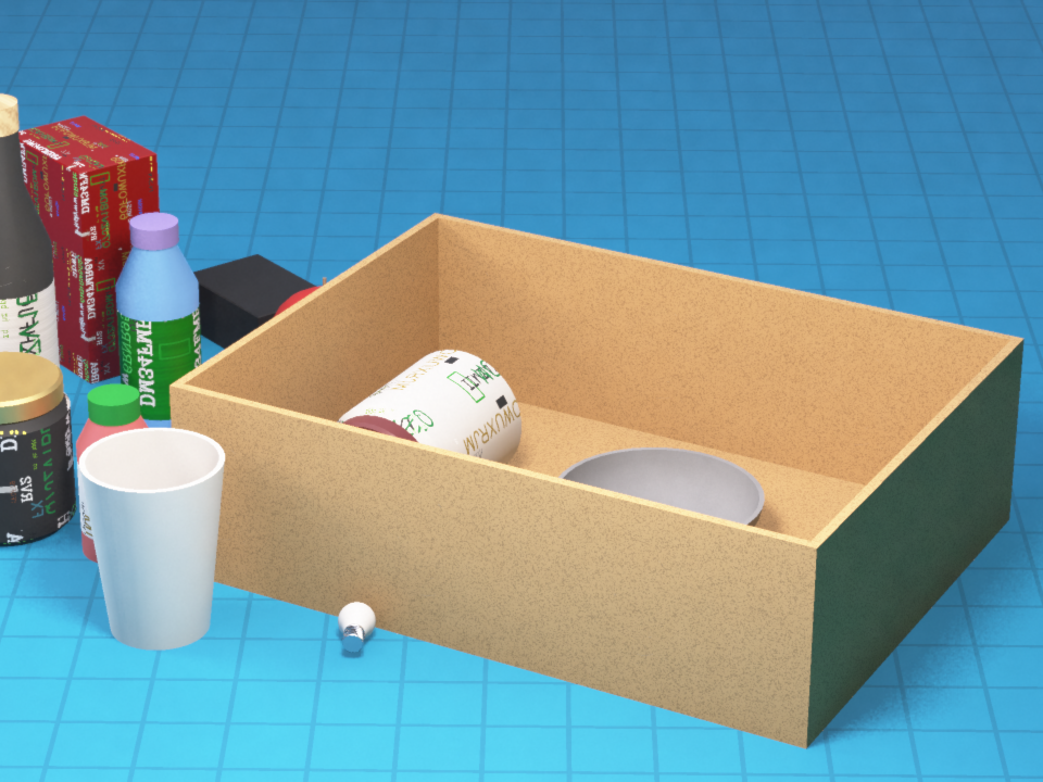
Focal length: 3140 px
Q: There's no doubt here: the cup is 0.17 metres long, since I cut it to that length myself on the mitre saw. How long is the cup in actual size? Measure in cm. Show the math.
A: True size = 17.0 cm (your figure)
No estimate is needed, so the answer is 17.0 cm.
